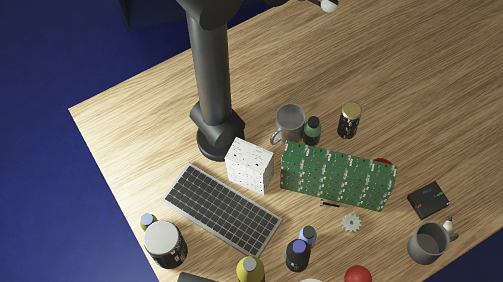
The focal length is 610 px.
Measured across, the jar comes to 9 cm.
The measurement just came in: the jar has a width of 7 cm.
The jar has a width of 7 cm.
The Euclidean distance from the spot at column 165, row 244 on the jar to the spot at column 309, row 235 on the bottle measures 28 cm.
